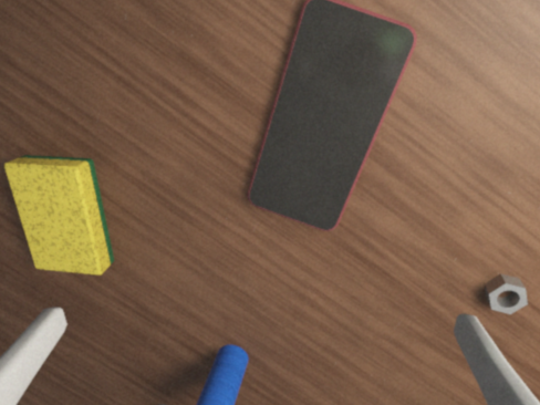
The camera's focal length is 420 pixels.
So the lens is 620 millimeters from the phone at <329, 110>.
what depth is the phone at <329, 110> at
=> 620 millimeters
